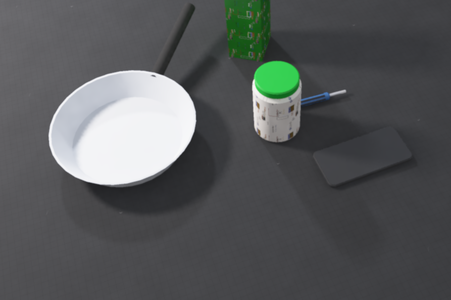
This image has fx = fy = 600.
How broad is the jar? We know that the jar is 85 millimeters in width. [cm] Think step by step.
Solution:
Actual size = 8.5 cm (as stated)
There's nothing to calculate: the width is 8.5 cm.
